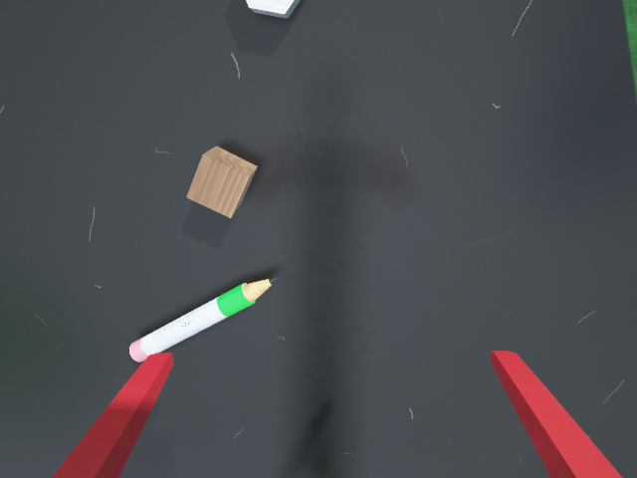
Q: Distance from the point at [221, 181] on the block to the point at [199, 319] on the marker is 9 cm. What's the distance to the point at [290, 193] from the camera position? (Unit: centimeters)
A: 20.9
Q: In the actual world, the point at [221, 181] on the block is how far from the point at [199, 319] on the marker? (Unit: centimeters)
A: 9
